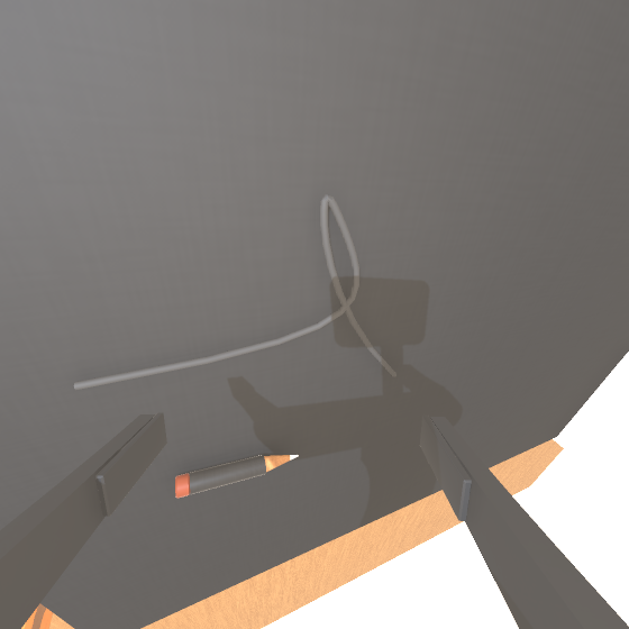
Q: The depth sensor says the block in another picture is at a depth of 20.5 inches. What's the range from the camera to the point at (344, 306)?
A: 7.5 inches
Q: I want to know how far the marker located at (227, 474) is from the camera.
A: 8.9 inches
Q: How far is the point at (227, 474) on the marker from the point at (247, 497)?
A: 2.8 inches
